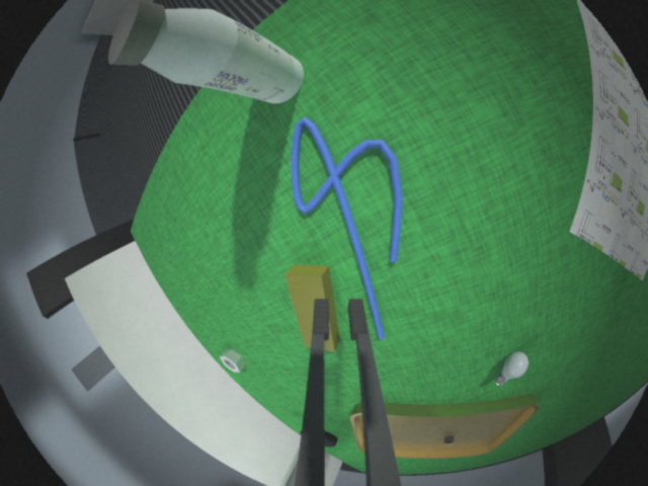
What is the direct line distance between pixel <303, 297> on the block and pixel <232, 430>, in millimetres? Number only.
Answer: 543
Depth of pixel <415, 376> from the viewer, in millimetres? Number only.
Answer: 207
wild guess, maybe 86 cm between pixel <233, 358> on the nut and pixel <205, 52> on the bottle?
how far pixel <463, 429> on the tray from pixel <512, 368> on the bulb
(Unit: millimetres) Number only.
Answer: 216
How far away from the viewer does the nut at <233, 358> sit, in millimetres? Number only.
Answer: 307
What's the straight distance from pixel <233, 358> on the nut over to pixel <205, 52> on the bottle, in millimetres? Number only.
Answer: 382
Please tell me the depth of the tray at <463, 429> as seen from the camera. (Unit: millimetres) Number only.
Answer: 221
